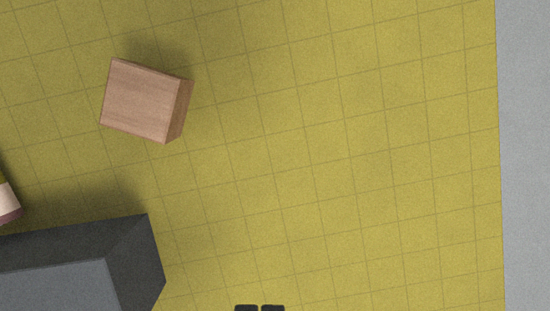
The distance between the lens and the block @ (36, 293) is 15.9 cm.
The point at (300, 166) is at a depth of 21 cm.
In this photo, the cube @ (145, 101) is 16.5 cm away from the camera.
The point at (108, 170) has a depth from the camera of 20.9 cm.
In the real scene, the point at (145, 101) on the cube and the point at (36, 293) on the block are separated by 11.5 cm, point to point.
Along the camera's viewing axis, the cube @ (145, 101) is 16.5 cm out.
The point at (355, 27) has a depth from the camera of 19.4 cm.
